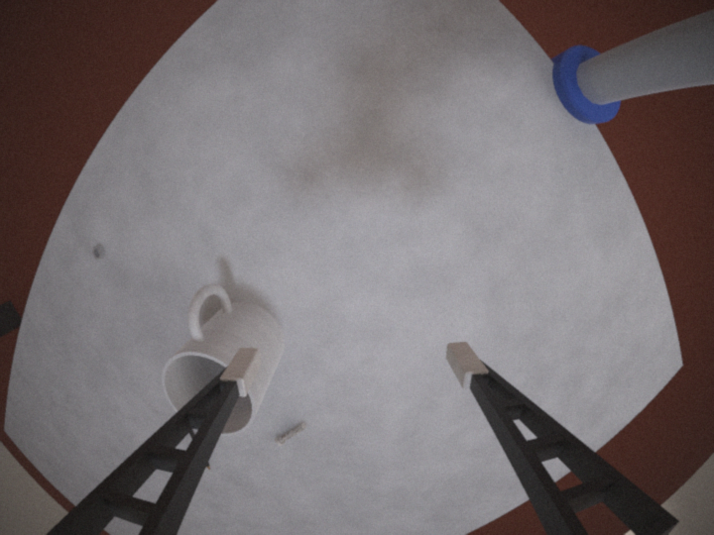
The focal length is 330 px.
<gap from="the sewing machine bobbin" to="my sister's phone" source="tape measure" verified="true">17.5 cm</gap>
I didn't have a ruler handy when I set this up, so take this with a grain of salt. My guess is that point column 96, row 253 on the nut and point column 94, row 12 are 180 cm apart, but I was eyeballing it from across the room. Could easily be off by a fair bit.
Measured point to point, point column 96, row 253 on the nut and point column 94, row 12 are 162.2 cm apart.
